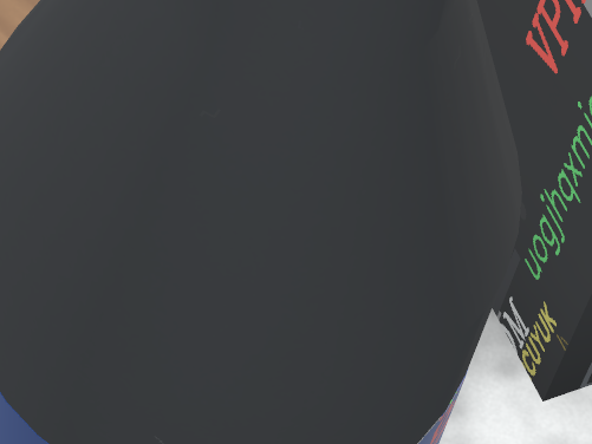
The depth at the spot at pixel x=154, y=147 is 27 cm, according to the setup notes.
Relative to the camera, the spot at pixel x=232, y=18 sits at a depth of 25.6 cm.
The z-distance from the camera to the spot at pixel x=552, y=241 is 42.7 cm.
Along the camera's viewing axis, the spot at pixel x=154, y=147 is 27 cm out.
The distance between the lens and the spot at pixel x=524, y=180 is 43 cm.
